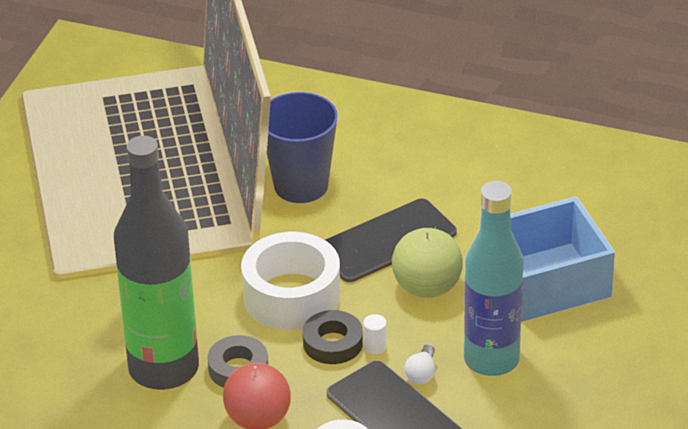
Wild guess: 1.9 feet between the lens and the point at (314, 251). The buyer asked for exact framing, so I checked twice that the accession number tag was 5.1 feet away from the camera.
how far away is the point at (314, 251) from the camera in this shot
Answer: 8.7 feet.
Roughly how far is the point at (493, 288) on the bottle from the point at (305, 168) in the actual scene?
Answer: 1.1 feet.
